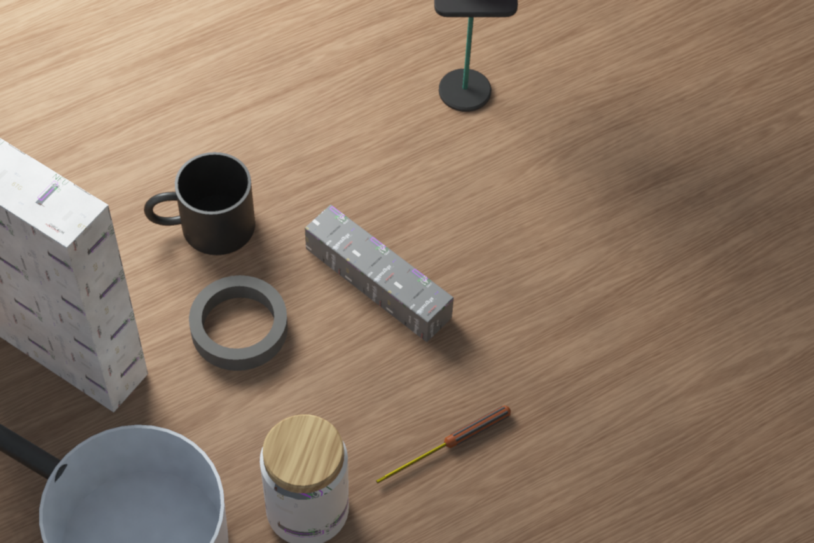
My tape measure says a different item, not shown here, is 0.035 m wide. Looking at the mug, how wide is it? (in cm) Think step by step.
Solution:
Distance ≈ 173.6 cm
Endpoints: (175, 178), (254, 227)
Size in the image = √((254 - 175)² + (227 - 178)²) = 93 px
Focal length ≈ 1610 px
True size = distance · size in the image / focal length = 173.6 · 93 / 1610 = 10.0 cm
